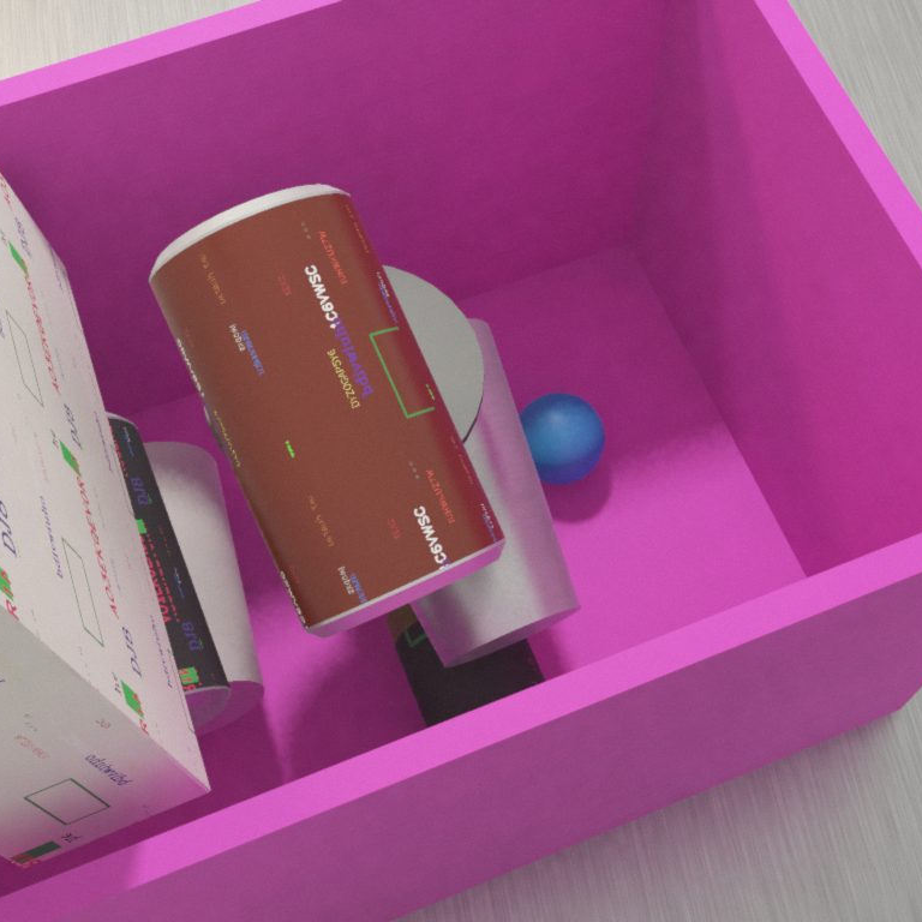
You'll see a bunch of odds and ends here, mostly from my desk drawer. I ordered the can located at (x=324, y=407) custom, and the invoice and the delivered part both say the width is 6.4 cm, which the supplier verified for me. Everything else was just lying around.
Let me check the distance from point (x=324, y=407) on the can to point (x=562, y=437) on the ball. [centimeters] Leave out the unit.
22.5
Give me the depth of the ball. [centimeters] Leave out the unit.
62.3
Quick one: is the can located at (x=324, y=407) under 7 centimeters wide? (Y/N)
Y
